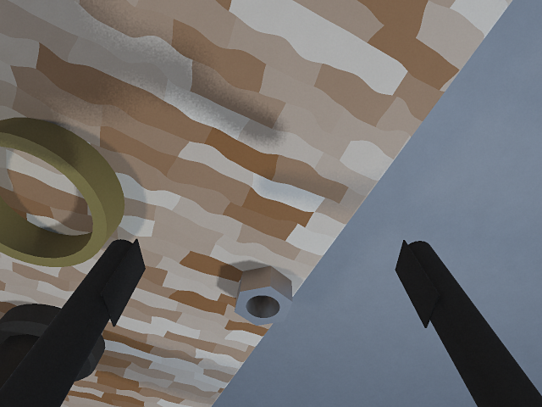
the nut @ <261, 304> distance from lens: 23.4 centimeters.
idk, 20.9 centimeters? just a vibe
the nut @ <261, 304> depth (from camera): 23.4 centimeters.
